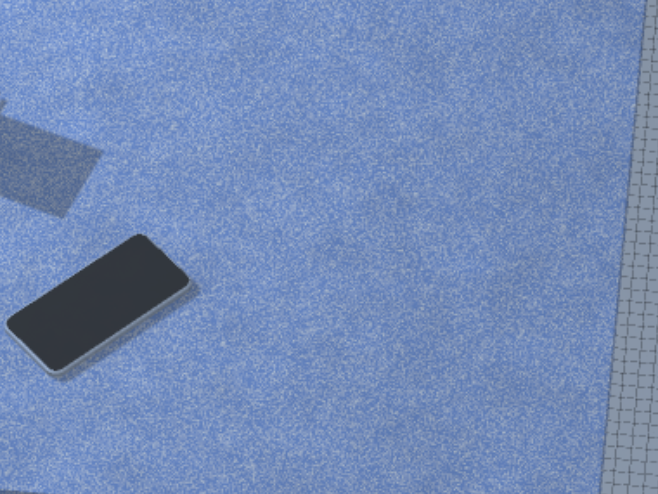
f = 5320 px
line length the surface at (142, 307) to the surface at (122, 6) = 0.34 meters.
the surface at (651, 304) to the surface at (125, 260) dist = 1.21 meters.
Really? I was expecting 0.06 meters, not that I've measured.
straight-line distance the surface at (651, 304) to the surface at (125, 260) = 1.21 meters.
